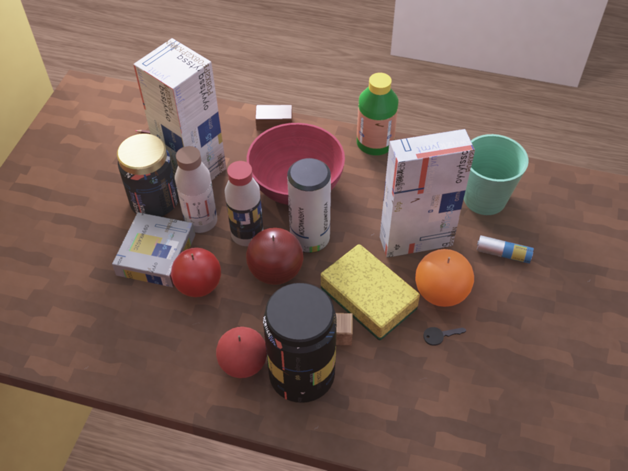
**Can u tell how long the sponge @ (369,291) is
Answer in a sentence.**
The longest visible dimension of the sponge @ (369,291) is 4.4 inches.

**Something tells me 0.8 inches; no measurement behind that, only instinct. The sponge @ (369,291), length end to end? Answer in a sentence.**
Along its longest axis, the sponge @ (369,291) measures 4.4 inches.

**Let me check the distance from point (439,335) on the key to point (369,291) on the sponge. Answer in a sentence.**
Going straight from point (439,335) on the key to point (369,291) on the sponge covers 4 inches.

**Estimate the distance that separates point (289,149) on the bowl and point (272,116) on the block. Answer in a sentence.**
The 3D distance between point (289,149) on the bowl and point (272,116) on the block comes to 2.7 inches.

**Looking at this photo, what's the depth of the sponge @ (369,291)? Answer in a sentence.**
The scene depth at the sponge @ (369,291) is 37.2 inches.

